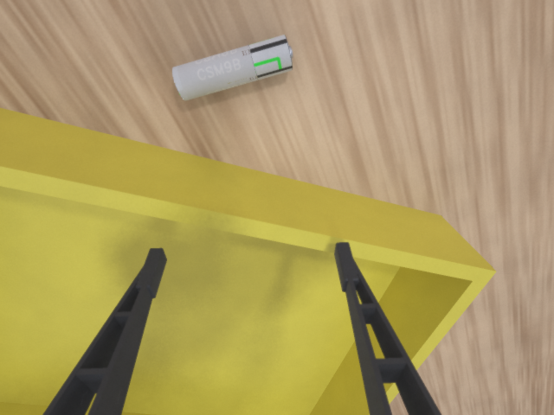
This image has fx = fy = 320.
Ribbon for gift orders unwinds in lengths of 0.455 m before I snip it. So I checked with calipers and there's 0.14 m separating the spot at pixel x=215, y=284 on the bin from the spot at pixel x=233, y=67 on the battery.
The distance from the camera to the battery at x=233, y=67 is 0.139 m.
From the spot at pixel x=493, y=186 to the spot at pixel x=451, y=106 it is 0.064 m.
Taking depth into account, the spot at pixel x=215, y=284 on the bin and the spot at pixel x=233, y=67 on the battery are 0.14 m apart.
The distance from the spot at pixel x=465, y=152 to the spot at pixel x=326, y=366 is 0.201 m.
